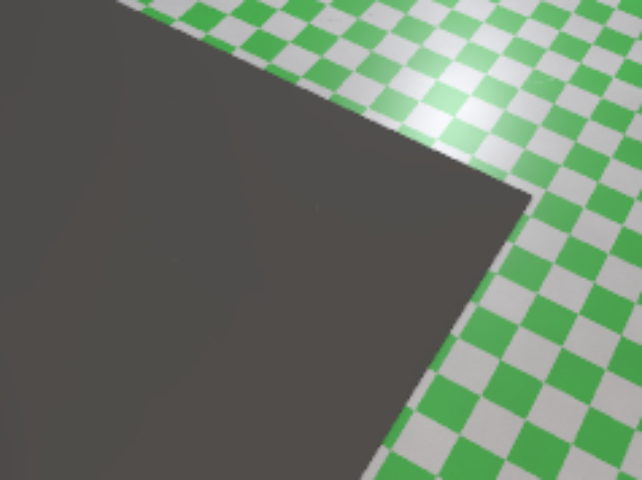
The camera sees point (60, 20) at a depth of 41.9 cm.
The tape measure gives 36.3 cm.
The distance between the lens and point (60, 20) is 36.3 cm.
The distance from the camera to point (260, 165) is 31.9 cm.
